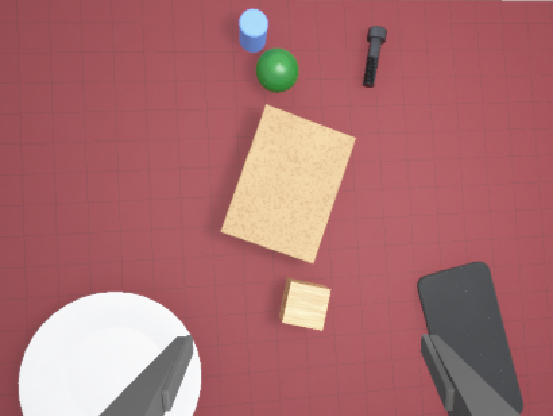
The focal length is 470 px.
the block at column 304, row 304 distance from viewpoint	41.1 cm
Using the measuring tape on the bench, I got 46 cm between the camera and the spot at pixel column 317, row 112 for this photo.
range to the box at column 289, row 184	41.5 cm
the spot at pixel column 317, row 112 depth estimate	46 cm
